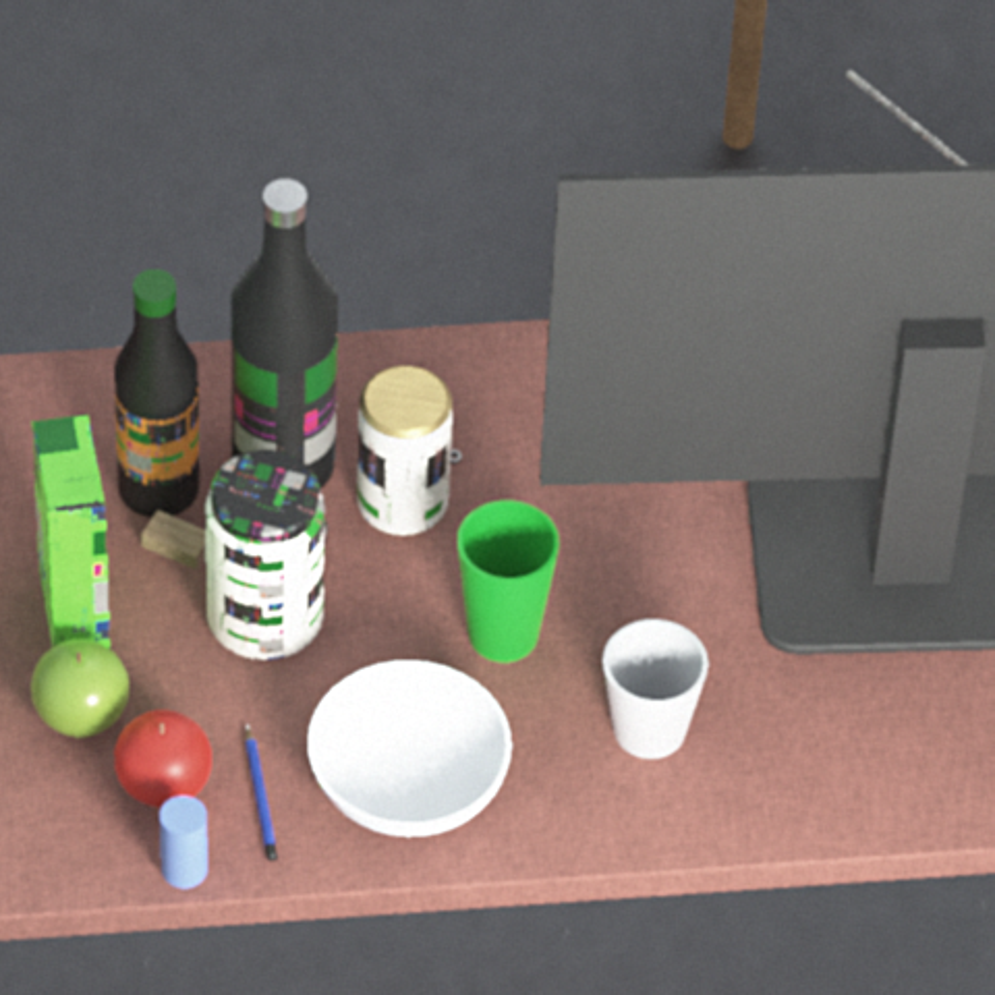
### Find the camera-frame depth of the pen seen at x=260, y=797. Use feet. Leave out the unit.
13.7

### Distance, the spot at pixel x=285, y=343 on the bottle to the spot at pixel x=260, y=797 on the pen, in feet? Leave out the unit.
1

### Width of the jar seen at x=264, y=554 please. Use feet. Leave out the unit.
0.3

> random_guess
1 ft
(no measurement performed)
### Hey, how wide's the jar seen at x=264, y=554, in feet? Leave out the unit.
0.3

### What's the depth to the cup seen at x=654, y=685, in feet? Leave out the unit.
13.8

